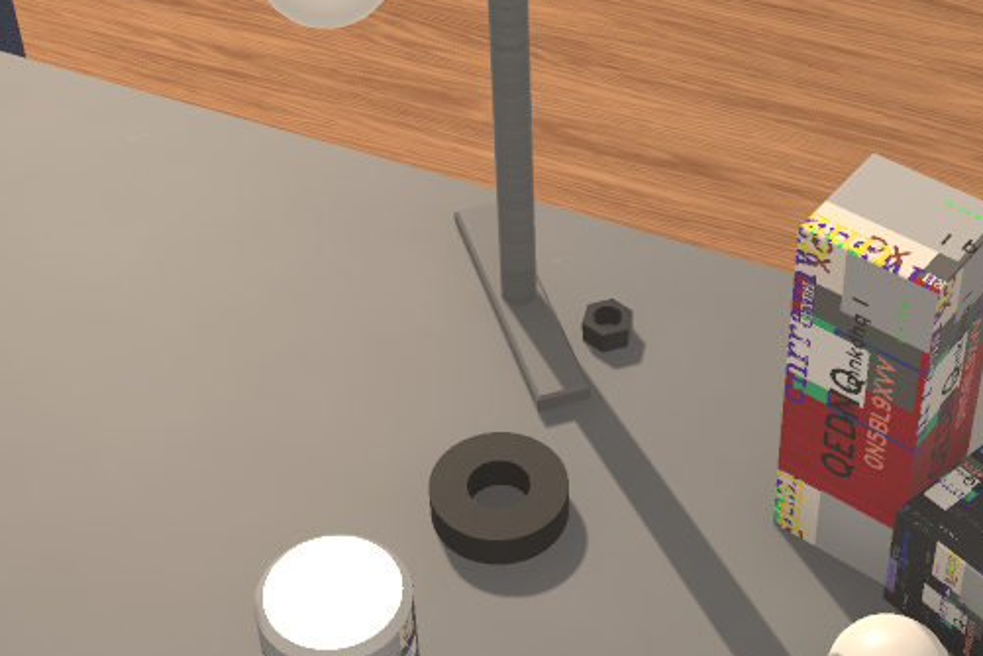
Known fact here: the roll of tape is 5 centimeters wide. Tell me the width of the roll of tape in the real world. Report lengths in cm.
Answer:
5 centimeters.
